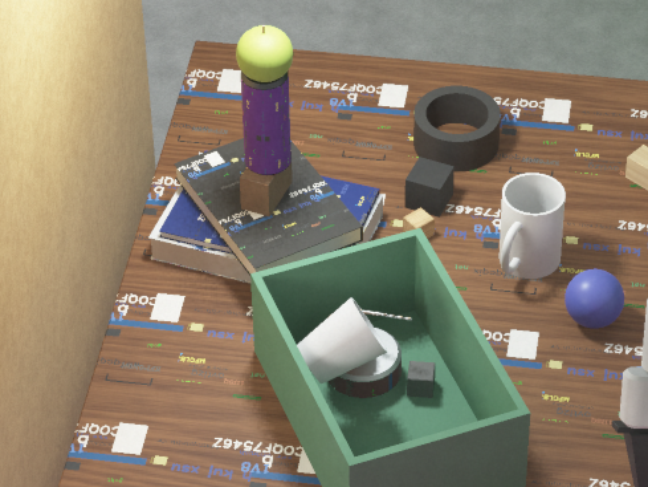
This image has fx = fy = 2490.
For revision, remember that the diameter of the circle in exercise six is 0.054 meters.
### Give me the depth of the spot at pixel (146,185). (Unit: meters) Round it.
3.3 meters

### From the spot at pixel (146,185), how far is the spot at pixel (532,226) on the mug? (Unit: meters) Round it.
0.7 meters

